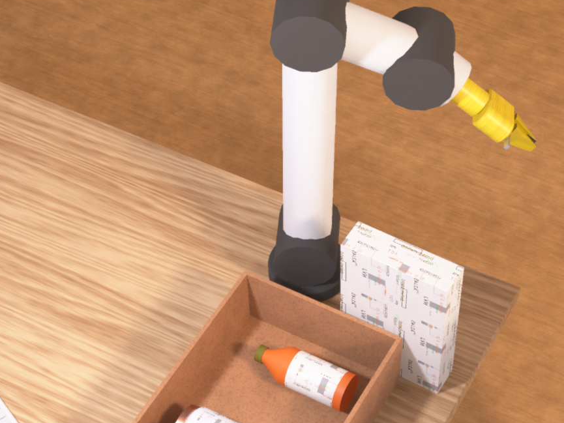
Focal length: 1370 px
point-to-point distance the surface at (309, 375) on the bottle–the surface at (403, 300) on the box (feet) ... 0.7
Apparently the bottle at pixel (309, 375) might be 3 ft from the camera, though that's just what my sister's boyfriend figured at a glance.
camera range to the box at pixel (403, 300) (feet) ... 7.1
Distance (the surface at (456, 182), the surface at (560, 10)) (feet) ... 2.7
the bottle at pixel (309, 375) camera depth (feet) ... 7.4
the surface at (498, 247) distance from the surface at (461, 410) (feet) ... 1.8
